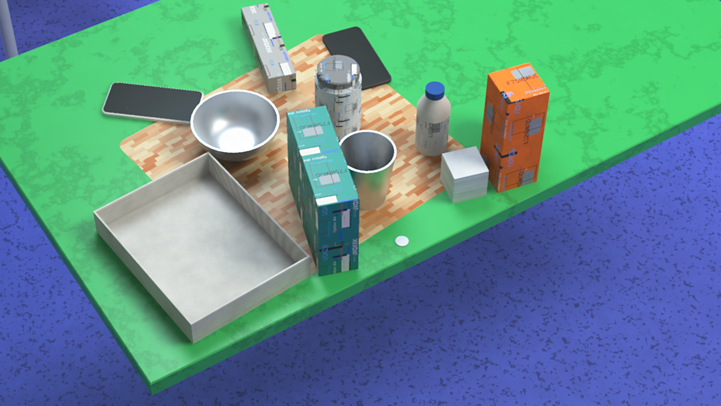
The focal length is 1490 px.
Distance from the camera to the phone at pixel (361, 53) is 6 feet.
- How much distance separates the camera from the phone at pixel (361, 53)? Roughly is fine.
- 6 feet
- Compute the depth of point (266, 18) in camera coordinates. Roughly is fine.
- about 6 feet
